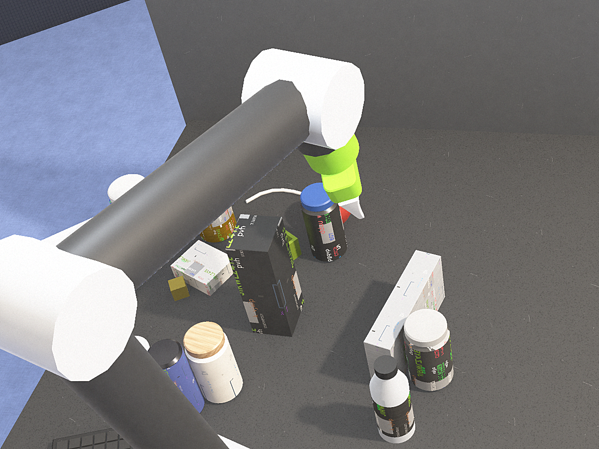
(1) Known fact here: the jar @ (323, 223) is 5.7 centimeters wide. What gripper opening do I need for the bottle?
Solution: 4.8 centimeters
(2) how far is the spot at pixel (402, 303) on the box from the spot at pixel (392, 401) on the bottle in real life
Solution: 16.6 centimeters
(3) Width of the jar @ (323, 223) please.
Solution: 5.7 centimeters
